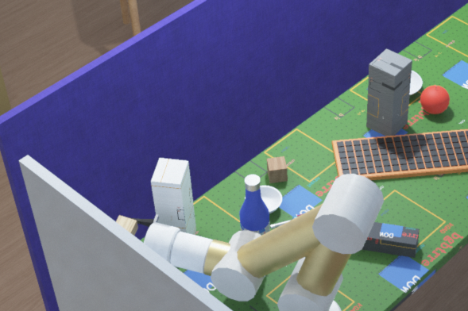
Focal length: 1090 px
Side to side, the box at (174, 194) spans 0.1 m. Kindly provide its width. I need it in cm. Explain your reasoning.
Physical size ≈ 10.0 cm (your figure)
There's nothing to calculate: the width is 10.0 cm.
